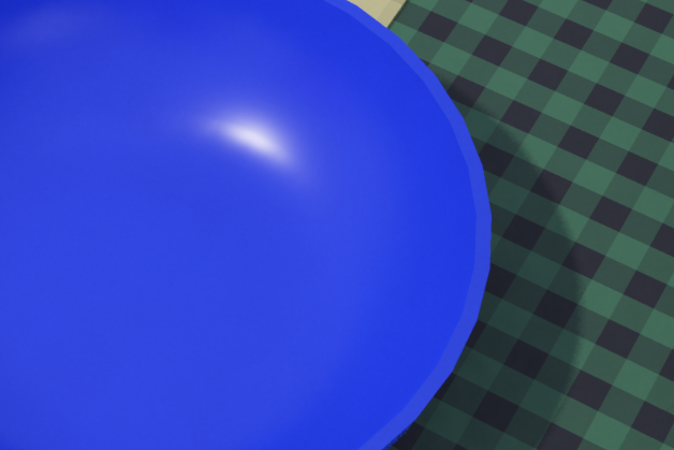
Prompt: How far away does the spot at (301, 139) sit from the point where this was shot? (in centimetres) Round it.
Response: 40 cm

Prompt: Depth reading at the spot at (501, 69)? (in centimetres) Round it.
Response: 43 cm

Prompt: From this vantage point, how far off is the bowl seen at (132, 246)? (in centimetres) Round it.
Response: 39 cm

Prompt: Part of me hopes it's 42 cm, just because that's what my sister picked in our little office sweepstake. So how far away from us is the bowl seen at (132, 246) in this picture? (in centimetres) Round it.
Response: 39 cm

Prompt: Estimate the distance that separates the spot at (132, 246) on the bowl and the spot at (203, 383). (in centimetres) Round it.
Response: 4 cm

